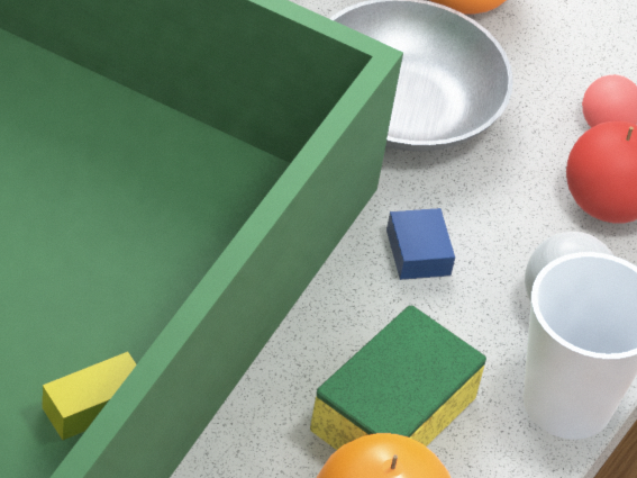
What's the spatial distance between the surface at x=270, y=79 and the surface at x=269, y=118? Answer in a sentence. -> As the crow flies, the surface at x=270, y=79 to the surface at x=269, y=118 is 0.03 m.
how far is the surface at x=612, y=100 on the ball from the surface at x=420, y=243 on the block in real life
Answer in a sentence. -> The surface at x=420, y=243 on the block and the surface at x=612, y=100 on the ball are 0.17 m apart.
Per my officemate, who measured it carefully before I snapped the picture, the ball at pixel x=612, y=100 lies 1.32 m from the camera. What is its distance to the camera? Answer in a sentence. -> The range from the camera to the ball at pixel x=612, y=100 is 1.32 m.
